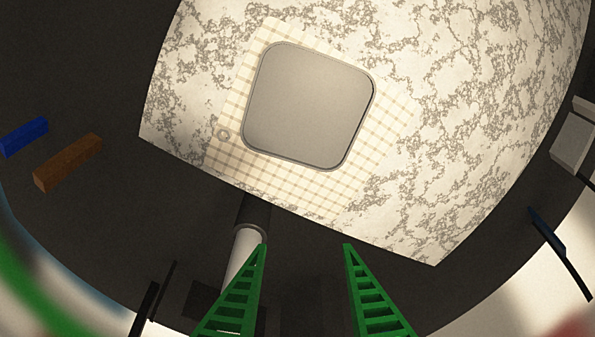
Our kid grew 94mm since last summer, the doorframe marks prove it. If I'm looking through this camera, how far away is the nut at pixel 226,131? 399mm
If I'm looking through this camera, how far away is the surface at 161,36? 850mm
